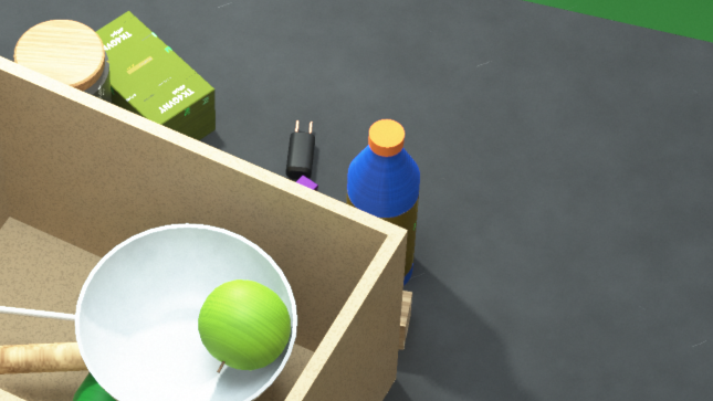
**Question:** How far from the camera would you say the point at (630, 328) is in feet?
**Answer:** 8.3

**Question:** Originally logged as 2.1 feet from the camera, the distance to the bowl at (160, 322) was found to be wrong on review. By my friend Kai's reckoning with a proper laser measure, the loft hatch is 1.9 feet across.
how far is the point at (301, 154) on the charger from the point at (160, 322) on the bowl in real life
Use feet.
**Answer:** 1.1

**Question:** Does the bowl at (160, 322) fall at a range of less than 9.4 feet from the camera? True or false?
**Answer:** True.

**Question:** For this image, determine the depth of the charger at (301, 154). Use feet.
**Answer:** 8.6

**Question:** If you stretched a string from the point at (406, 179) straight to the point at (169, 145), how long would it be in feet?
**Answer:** 0.7

